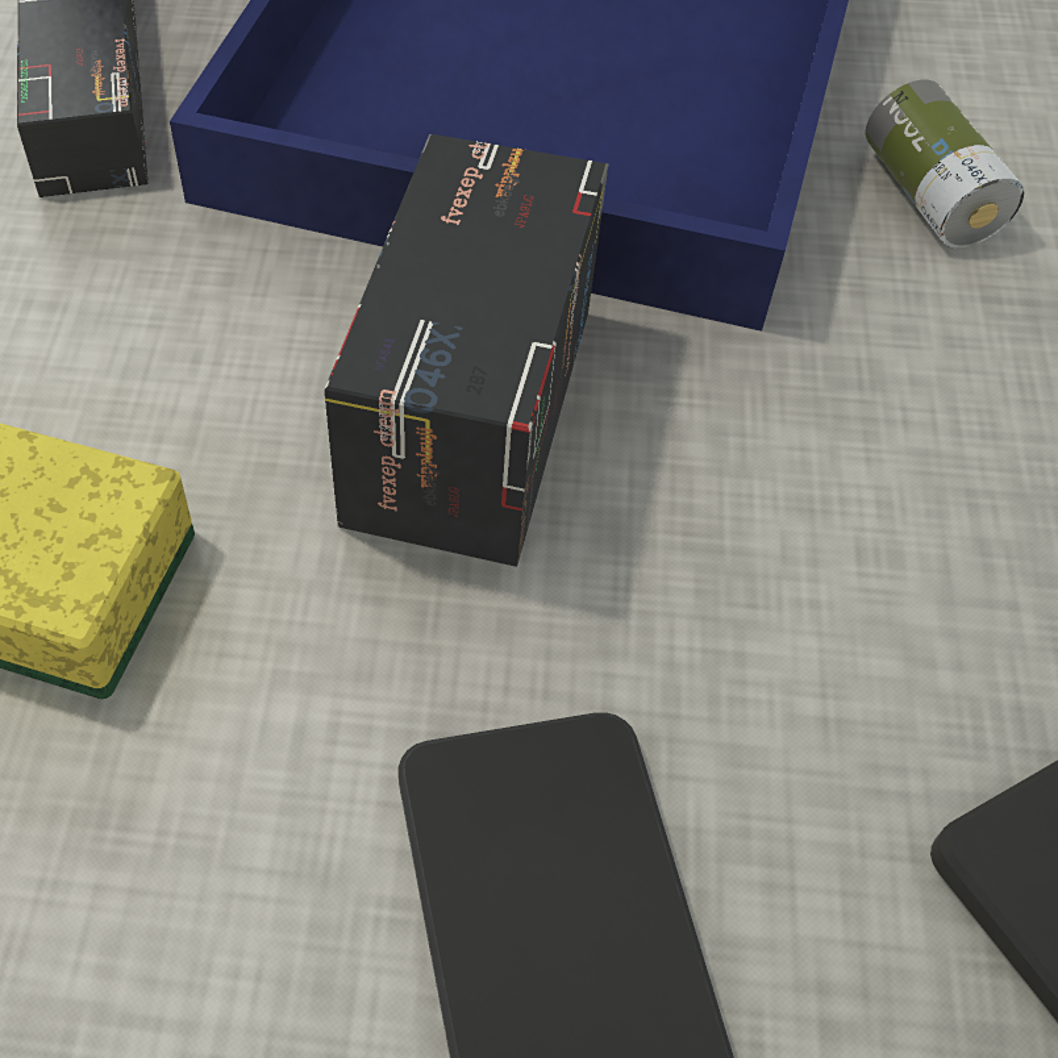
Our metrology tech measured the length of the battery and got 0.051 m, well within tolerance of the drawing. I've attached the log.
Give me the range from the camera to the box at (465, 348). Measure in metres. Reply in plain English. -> Depth: 0.295 m.
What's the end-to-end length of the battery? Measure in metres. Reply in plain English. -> 0.051 m.
